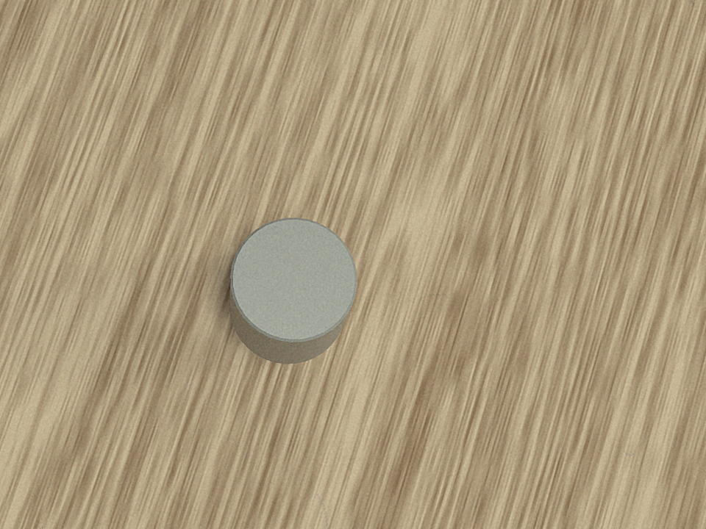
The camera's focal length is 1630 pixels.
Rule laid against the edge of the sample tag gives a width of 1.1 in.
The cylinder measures 1.2 in across.
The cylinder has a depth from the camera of 15.8 in.
